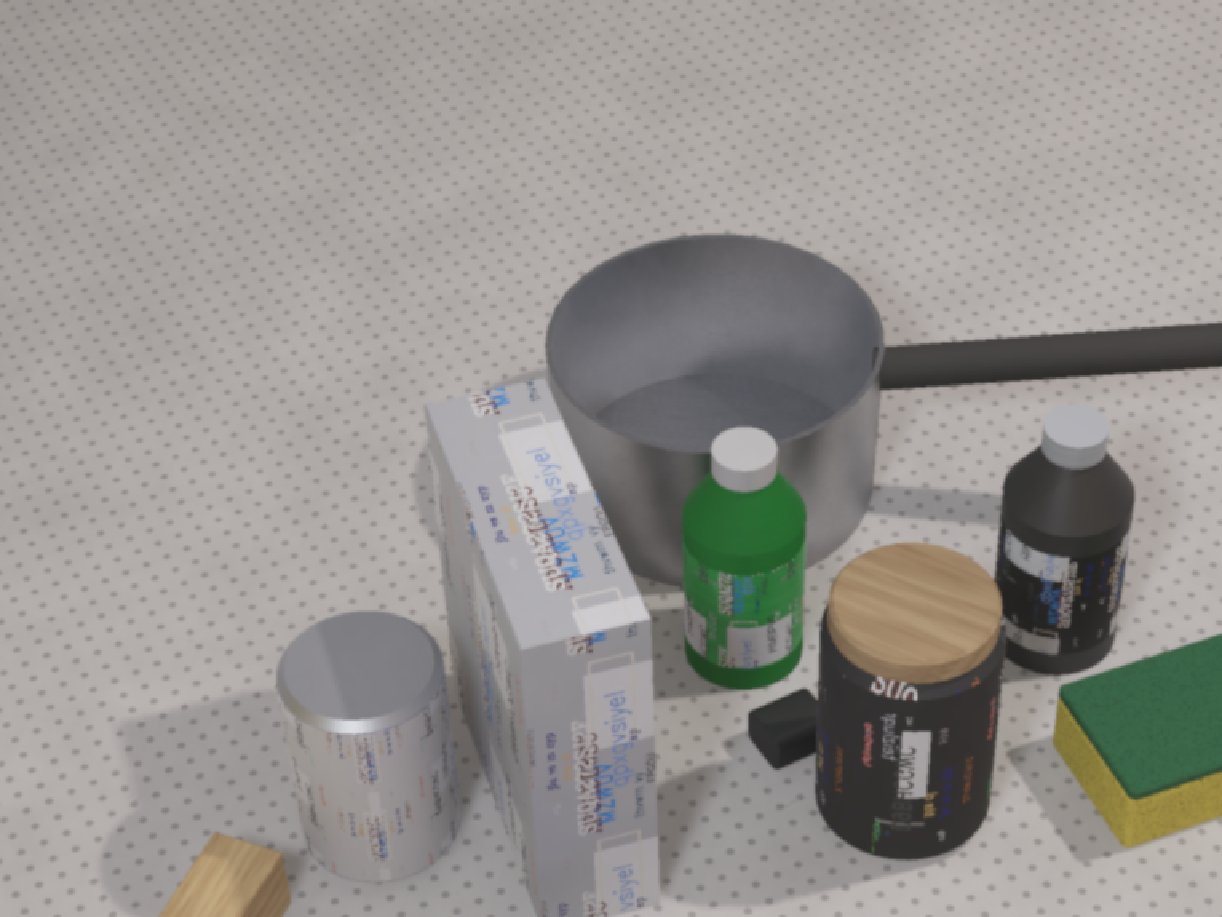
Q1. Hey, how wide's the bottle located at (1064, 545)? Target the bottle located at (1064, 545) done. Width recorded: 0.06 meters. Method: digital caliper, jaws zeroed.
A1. 0.06 meters

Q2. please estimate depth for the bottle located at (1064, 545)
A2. Approximately 1.274 meters

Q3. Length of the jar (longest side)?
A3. Approximately 0.147 meters

